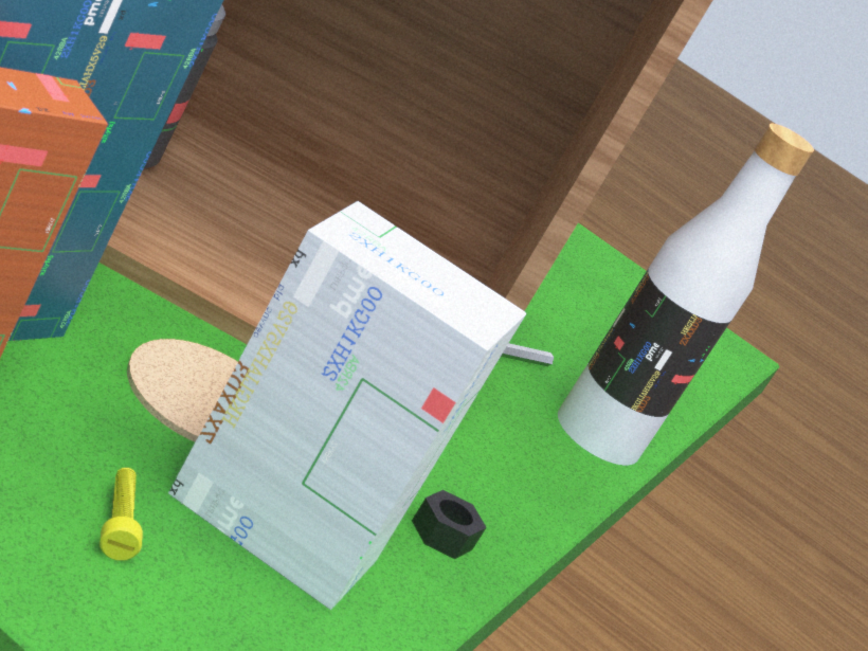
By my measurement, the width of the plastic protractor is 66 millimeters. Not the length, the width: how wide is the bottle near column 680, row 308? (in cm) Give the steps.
Distance from the camera ≈ 109.9 cm
Opposite edges: (651, 264), (732, 318)
Size in pixels = √((732 - 651)² + (318 - 264)²) = 97 px
Focal length ≈ 1800 px
Physical size = distance from the camera × size in pixels / focal length = 109.9 × 97 / 1800 = 5.9 cm
